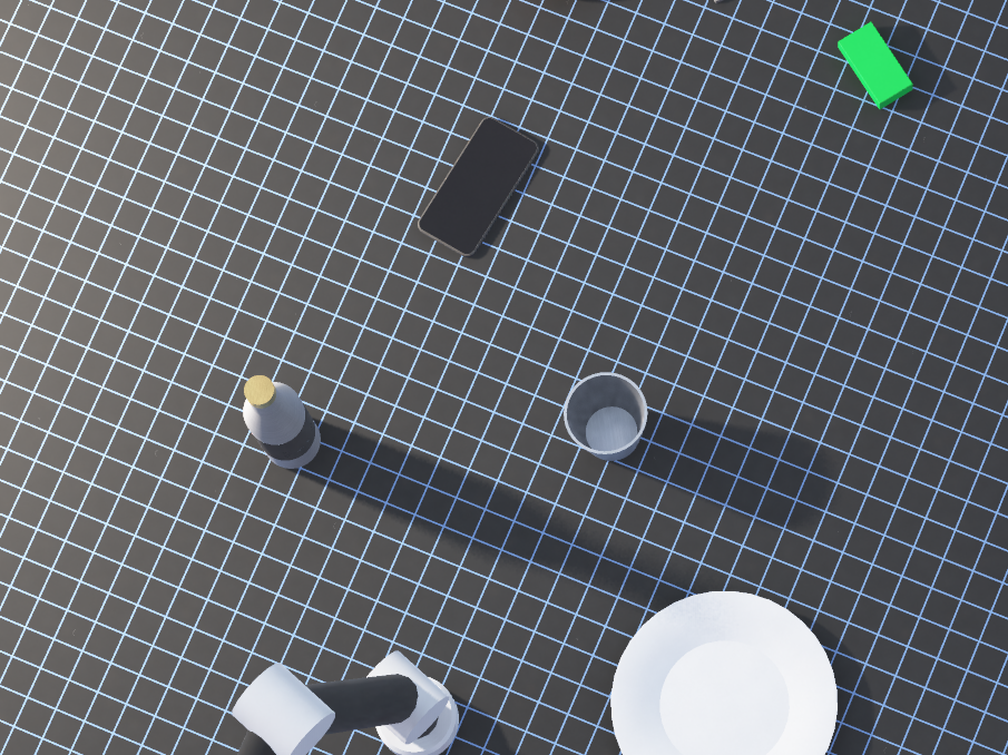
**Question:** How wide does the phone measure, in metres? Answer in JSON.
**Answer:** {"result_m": 0.07}

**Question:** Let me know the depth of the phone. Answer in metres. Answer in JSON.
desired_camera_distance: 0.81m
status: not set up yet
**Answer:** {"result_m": 4.48}

